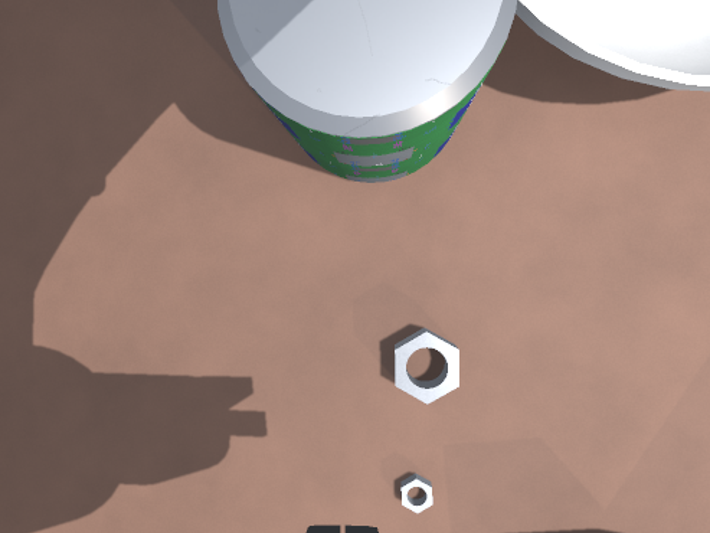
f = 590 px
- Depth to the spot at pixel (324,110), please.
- 0.144 m
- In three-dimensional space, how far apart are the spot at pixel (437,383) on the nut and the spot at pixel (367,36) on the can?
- 0.148 m
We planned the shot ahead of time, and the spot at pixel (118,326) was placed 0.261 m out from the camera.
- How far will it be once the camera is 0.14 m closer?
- 0.121 m
